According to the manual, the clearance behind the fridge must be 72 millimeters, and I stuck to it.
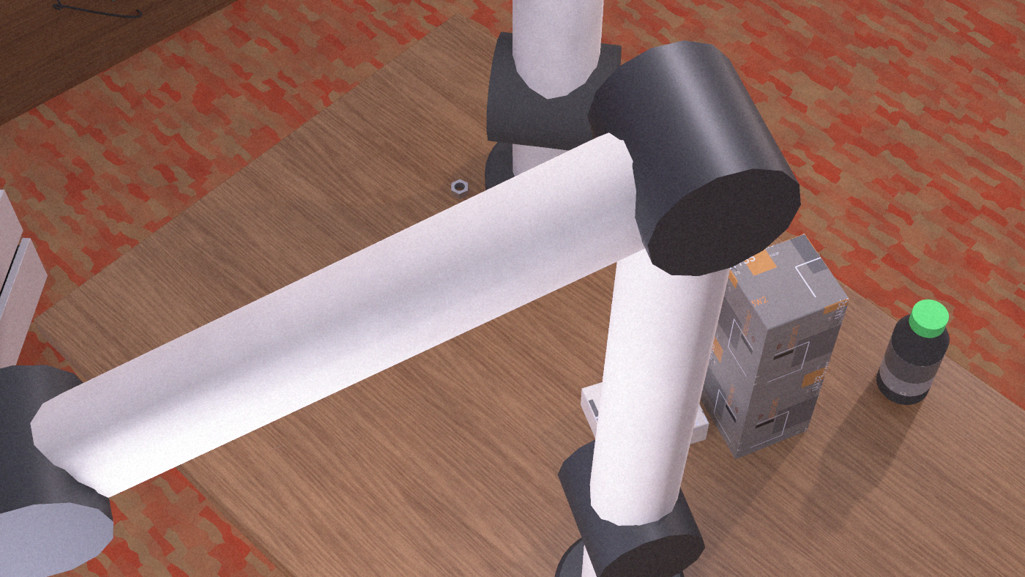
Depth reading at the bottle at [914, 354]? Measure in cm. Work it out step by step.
Physical size ≈ 4.6 cm
Edges: (889, 340), (940, 362)
Size in the image = √((940 - 889)² + (362 - 340)²) = 56 px
Focal length ≈ 1470 px
Depth = focal length × physical size / size in the image = 1470 × 4.6 / 56 = 120.7 cm
